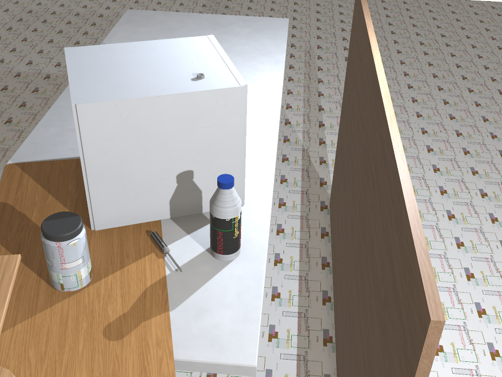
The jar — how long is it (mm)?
139

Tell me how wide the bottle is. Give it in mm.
57

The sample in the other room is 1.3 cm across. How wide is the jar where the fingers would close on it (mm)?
70

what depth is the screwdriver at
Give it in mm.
1121

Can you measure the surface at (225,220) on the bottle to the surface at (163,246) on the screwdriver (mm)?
145

